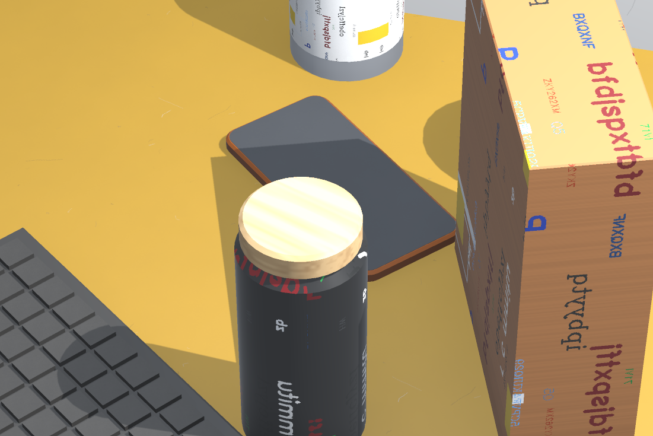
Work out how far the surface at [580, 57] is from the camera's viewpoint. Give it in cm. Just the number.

106.7

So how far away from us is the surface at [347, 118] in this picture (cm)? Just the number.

133.9

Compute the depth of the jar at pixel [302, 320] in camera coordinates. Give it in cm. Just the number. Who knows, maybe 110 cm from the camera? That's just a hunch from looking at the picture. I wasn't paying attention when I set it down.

107.7

